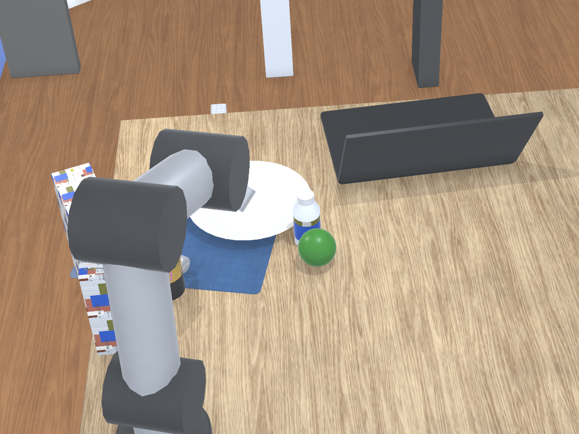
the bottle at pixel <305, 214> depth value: 1.82 metres
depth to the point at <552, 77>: 3.77 metres
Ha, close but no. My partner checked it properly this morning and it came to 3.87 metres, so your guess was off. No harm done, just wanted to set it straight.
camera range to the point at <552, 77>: 3.87 metres
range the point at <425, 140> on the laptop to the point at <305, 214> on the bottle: 0.26 metres
